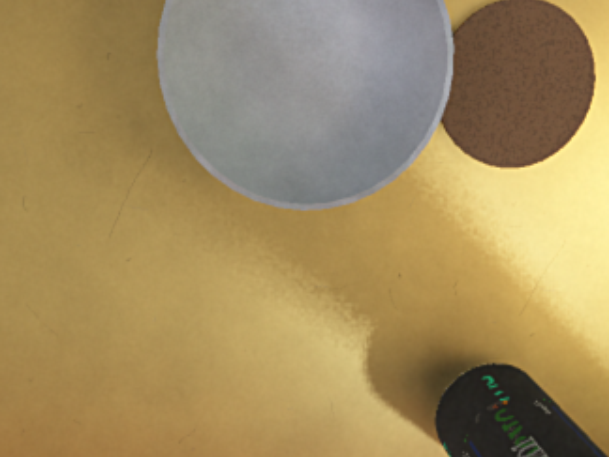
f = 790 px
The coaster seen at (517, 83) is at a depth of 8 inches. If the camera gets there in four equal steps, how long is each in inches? 2 inches
